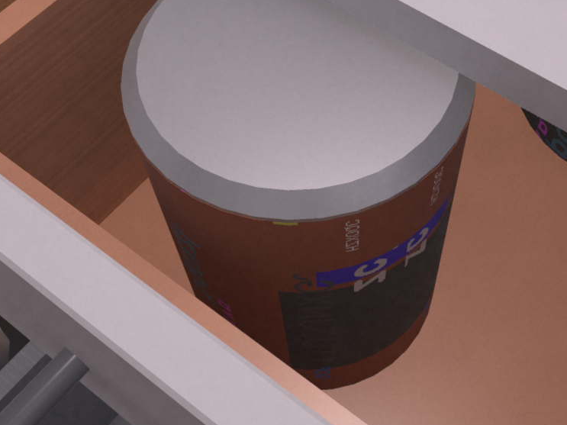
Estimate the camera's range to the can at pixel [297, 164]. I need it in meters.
about 0.154 m
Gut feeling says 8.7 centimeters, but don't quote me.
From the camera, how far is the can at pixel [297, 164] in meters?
about 0.154 m
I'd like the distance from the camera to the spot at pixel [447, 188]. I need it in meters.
about 0.175 m
